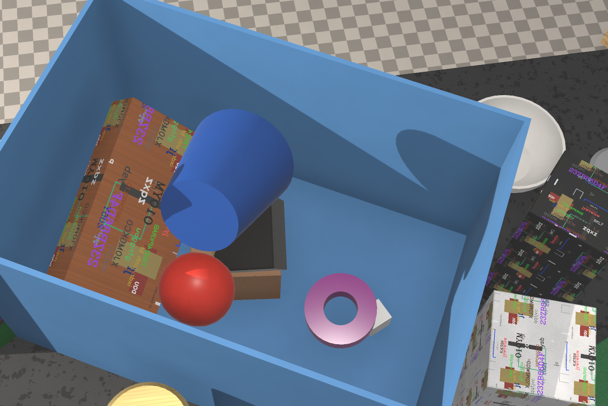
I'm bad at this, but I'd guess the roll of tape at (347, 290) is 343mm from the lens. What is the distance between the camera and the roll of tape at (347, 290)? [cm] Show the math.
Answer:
Real size ≈ 6.7 cm
Edges: (304, 310), (376, 310)
Apparent size = 376 - 304 = 72 px
Focal length ≈ 840 px
Distance from the camera = focal length × real size / apparent size = 840 × 6.7 / 72 = 78.2 cm
